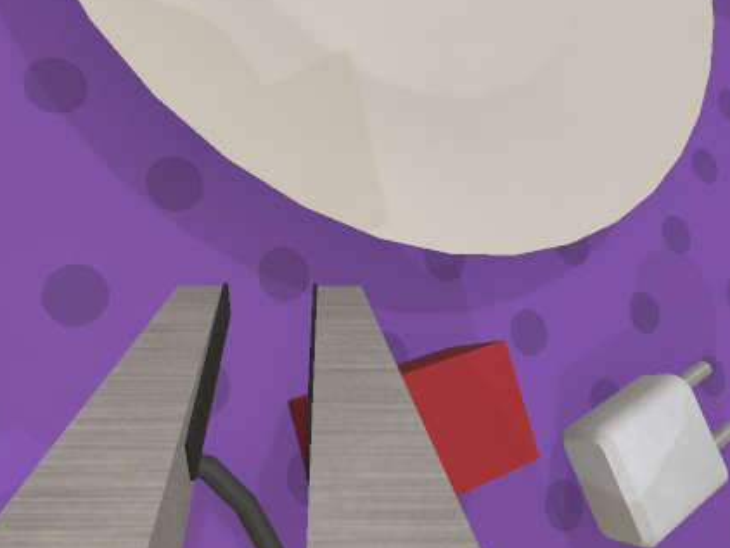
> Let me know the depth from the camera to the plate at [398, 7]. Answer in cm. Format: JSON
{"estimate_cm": 18.1}
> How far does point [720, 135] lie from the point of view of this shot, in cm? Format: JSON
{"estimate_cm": 24.2}
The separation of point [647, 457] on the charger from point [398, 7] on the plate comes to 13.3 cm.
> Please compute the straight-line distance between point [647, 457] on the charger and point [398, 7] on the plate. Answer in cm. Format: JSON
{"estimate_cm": 13.3}
